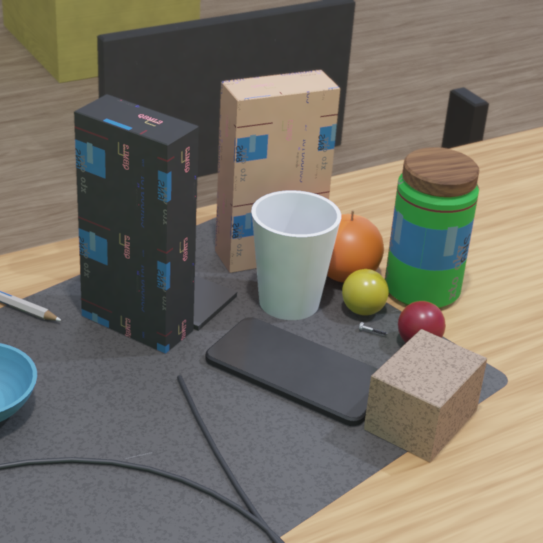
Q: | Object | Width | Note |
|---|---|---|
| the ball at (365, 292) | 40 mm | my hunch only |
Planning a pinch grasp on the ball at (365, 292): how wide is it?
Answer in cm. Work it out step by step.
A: Distance from the camera ≈ 99.2 cm
Endpoints: (342, 292), (388, 292)
Size in pixels = 388 - 342 = 46 px
Focal length ≈ 1160 px
True size = distance from the camera * size in pixels / focal length = 99.2 * 46 / 1160 = 3.9 cm
